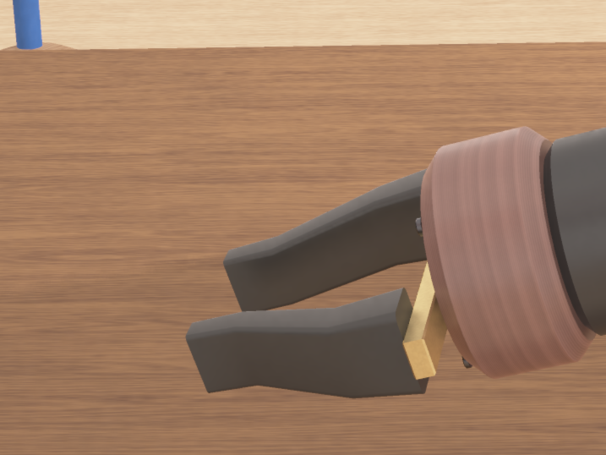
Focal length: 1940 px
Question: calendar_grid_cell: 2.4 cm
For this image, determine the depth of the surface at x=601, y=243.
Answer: Roughly 50.3 cm from the viewpoint.

